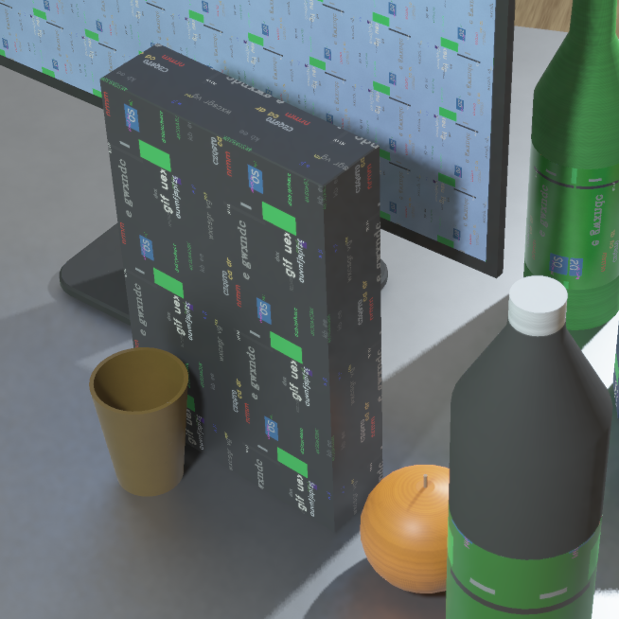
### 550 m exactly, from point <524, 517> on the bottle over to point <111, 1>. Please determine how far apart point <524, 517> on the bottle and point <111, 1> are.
Roughly 551 millimetres. The 550 m figure must have the wrong number or unit.

